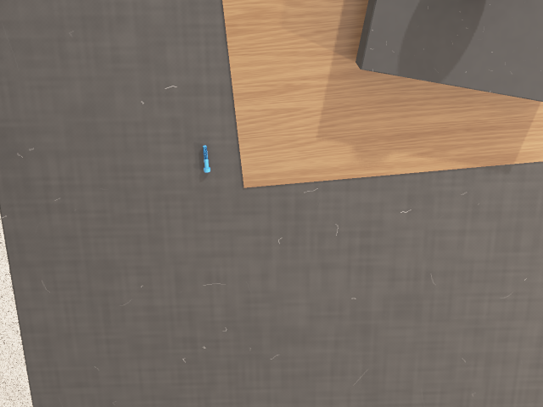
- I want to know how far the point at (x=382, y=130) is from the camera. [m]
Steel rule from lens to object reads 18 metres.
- I think there's been a mix-up: it looks like 0.491 metres, not 18 metres.
